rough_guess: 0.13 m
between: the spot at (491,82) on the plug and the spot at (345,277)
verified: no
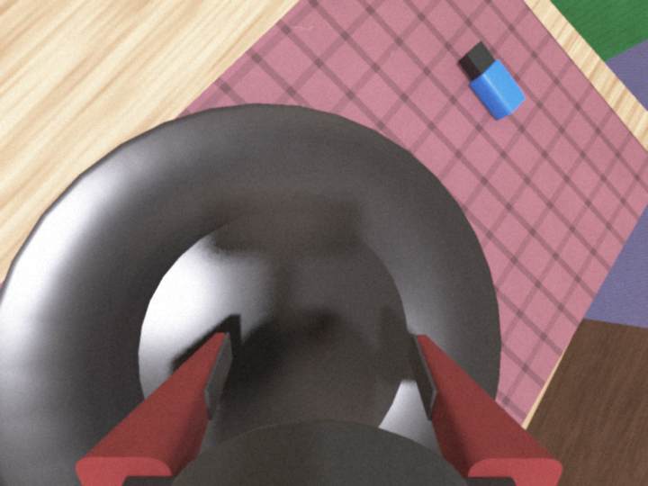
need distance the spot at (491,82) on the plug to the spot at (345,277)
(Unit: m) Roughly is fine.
0.15 m
